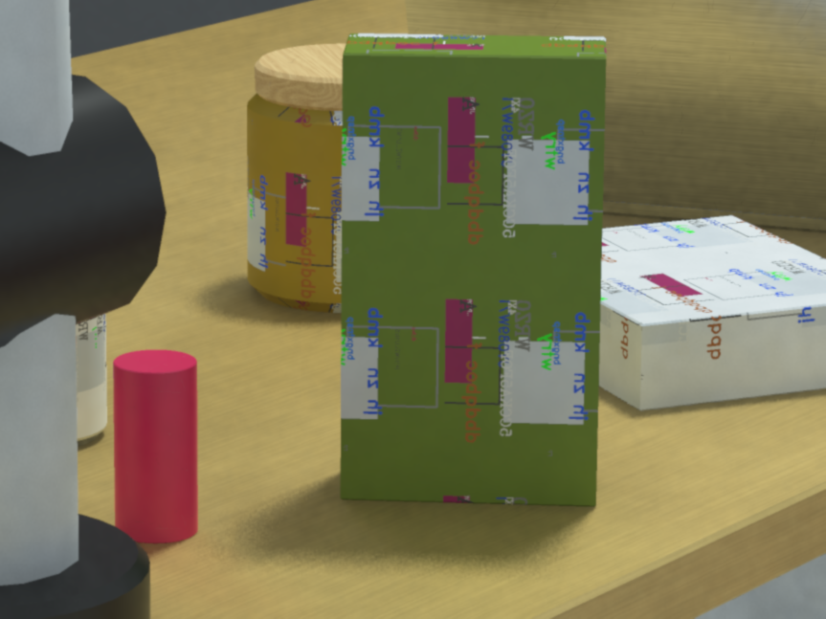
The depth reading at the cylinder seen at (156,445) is 4.5 feet.
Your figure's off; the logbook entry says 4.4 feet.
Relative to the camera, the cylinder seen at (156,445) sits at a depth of 4.4 feet.
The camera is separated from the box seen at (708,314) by 4.9 feet.
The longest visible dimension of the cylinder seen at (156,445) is 0.2 feet.
